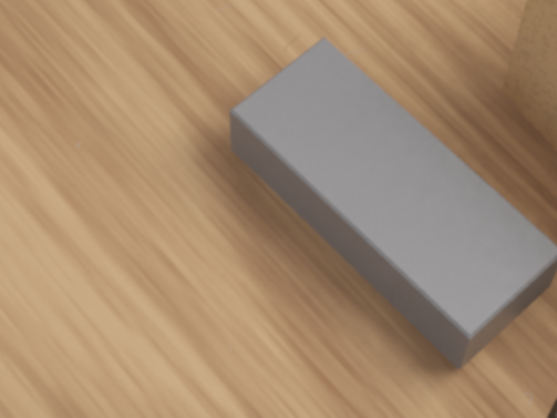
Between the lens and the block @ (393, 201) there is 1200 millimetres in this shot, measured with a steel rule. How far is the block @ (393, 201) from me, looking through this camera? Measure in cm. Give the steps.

Depth ≈ 120.0 cm, as given
So the depth is 120.0 cm.
